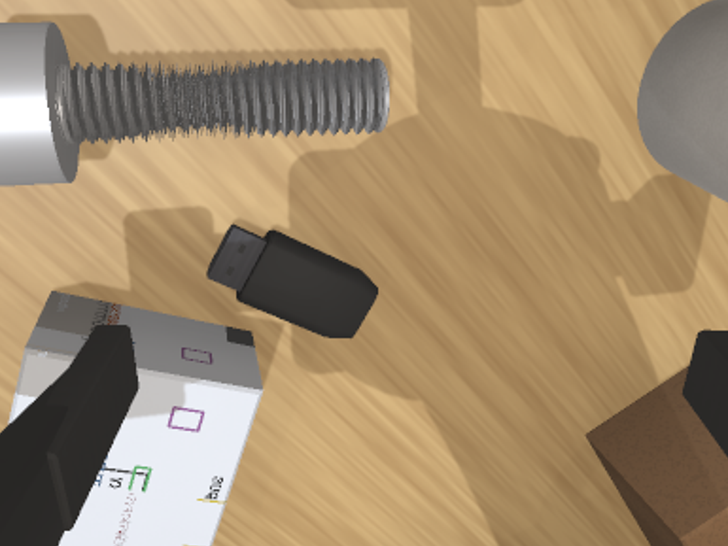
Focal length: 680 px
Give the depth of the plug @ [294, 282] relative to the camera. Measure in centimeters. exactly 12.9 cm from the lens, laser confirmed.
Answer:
12.9 cm
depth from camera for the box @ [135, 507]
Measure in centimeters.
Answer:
11.8 cm
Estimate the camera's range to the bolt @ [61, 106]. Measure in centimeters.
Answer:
9.7 cm
